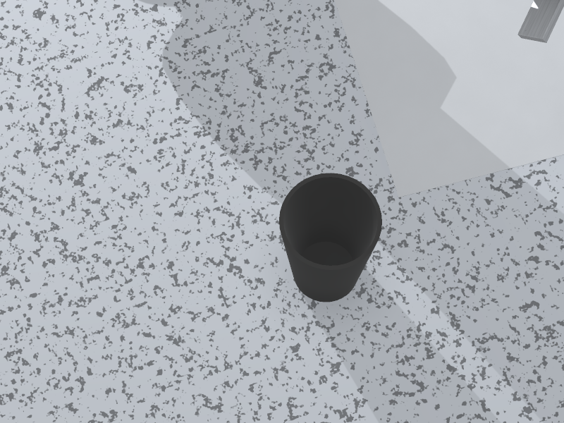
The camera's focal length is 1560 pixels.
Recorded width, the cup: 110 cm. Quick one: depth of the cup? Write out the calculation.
110 cm can't be right, so I'll go by the picture.
Physical size ≈ 6.7 cm
Opposite edges: (280, 212), (369, 256)
Size in pixels = √((369 - 280)² + (256 - 212)²) = 99 px
Distance from the camera = focal length × physical size / size in pixels = 1560 × 6.7 / 99 = 105.6 cm
